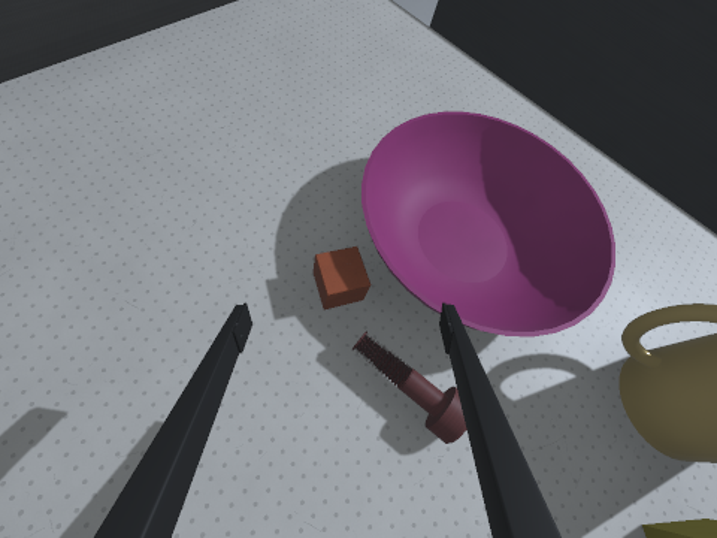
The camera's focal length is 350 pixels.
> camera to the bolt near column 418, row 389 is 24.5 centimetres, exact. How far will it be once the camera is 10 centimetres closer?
14.5 centimetres
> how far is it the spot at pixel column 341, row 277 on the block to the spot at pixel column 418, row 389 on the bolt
9.6 centimetres
